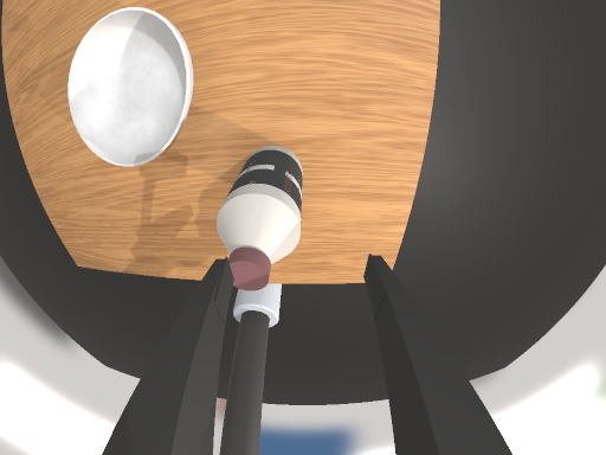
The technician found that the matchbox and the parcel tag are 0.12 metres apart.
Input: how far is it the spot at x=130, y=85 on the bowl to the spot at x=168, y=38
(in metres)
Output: Approx. 0.08 metres
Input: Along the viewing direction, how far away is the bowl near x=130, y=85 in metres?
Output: Approx. 0.201 metres
